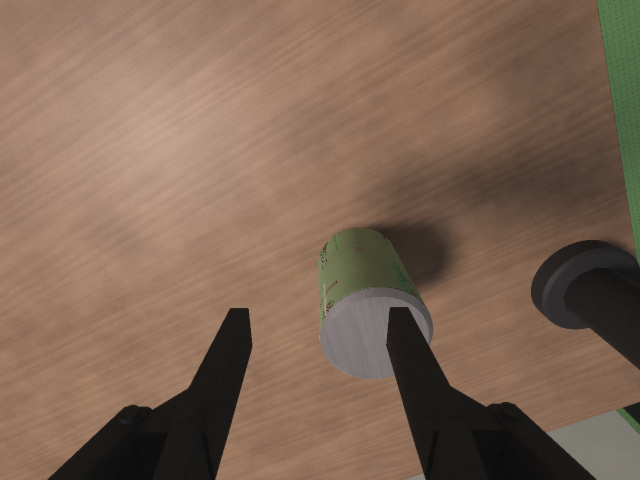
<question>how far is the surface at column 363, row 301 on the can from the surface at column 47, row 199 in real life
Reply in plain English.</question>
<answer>A string stretched from the surface at column 363, row 301 on the can to the surface at column 47, row 199 would measure 28.5cm.</answer>
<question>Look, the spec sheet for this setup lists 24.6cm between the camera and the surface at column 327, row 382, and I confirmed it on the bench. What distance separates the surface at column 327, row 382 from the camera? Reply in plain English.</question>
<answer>In camera coordinates, the surface at column 327, row 382 has a depth of 24.6cm.</answer>
